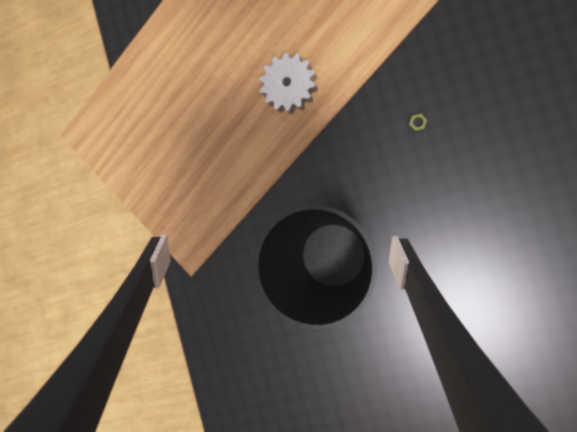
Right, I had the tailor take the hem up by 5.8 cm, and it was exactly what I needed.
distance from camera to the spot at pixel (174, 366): 112.3 cm
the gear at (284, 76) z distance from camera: 39.5 cm
